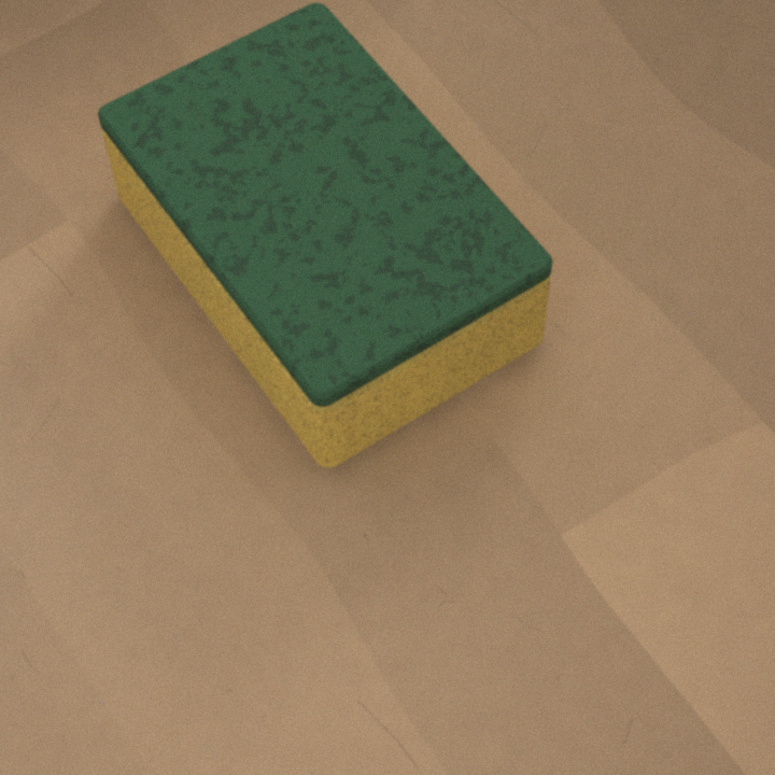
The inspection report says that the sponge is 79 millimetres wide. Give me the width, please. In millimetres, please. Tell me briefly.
The true width of the sponge is 79 millimetres.

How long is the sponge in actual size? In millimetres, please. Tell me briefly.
Along its longest axis, the sponge measures 116 millimetres.

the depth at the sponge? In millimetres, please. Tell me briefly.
The z-distance from the camera to the sponge is 413 millimetres.

